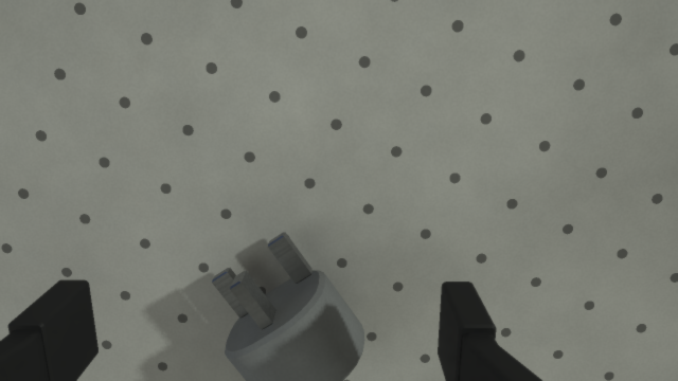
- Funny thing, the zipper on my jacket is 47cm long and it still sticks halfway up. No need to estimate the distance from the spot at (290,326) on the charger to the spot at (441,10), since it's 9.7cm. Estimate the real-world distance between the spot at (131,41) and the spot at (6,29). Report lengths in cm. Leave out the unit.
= 3.6
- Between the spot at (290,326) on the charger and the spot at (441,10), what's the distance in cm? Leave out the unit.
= 9.7
